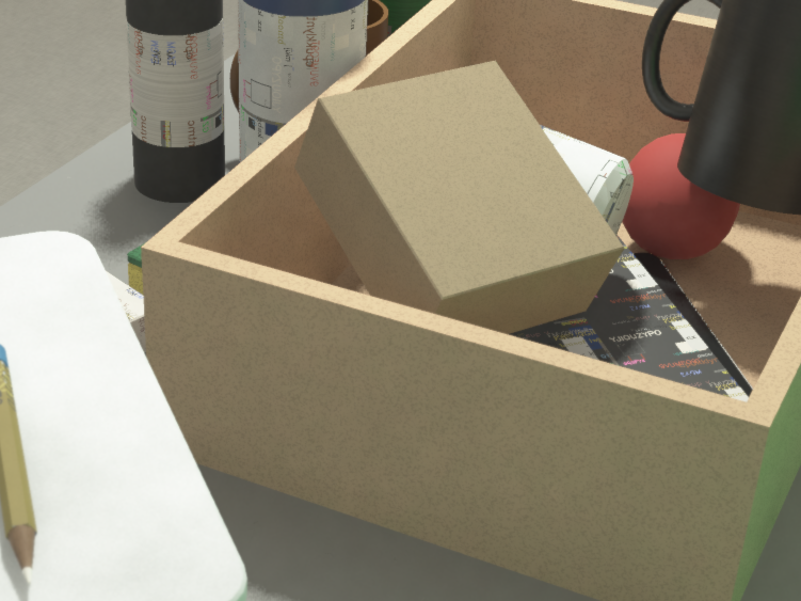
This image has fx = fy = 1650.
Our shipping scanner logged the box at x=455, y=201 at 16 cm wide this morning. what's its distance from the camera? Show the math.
Physical size = 16.0 cm, as given
Edges: (356, 270), (548, 138)
Size in the image = sqrt((548 - 356)^2 + (270 - 138)^2) = 233 px
Distance = focal length * physical size / size in the image = 1650 * 16.0 / 233 = 113.3 cm
